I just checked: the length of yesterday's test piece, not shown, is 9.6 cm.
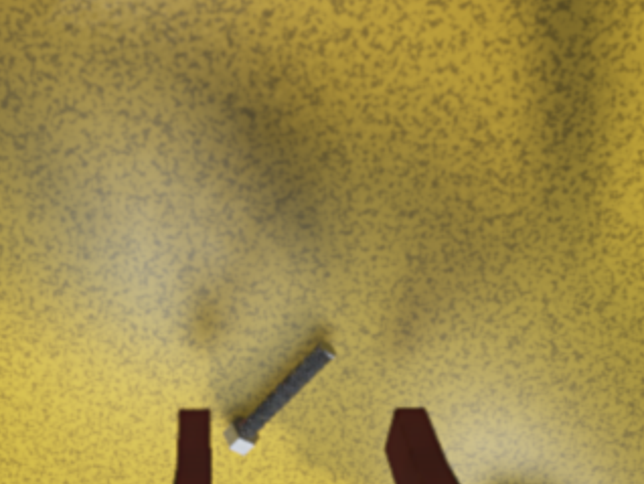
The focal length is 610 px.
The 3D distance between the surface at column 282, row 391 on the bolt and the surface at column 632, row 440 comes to 11.5 cm.
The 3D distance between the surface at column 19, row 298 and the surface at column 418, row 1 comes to 12.2 cm.
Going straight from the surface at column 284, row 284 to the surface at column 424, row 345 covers 4.6 cm.
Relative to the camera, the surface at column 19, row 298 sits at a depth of 15.4 cm.
